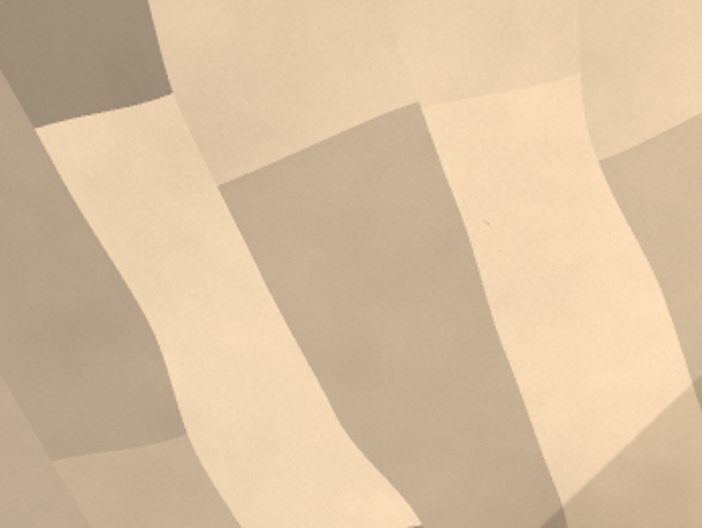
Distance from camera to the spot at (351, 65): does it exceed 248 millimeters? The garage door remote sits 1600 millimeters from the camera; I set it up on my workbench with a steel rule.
No
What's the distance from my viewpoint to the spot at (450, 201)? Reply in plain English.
212 millimeters, roughly.
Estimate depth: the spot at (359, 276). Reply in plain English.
Somewhere near 220 millimeters.
